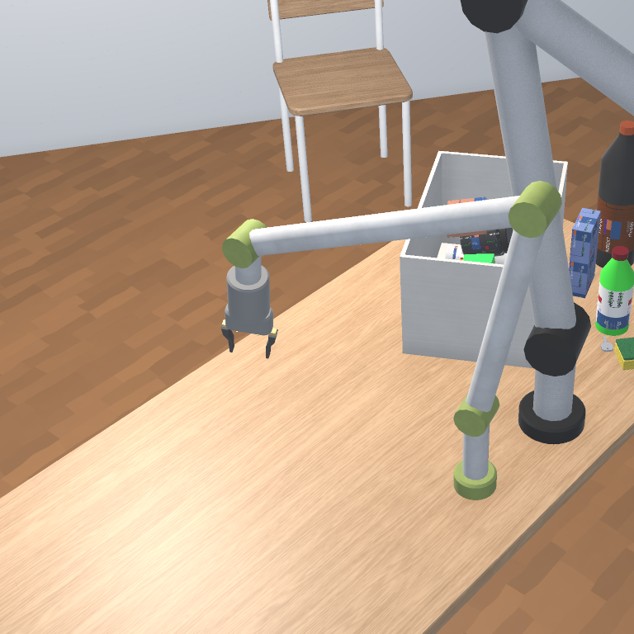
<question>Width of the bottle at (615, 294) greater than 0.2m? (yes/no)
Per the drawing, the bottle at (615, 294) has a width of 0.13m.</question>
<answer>No.</answer>
